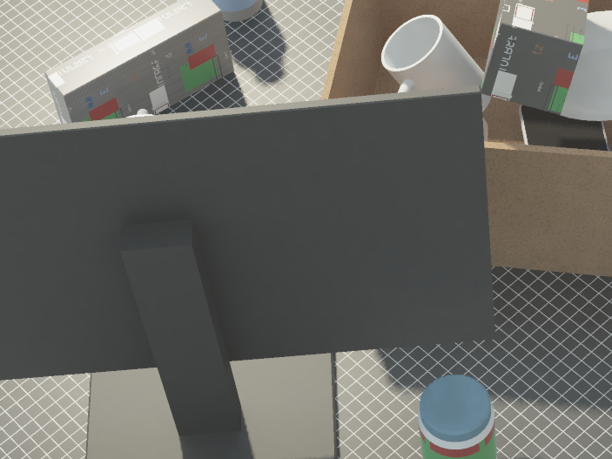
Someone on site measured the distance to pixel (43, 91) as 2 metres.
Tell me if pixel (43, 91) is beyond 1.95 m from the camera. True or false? true
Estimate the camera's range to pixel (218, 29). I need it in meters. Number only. 1.93
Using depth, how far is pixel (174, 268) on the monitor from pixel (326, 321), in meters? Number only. 0.17
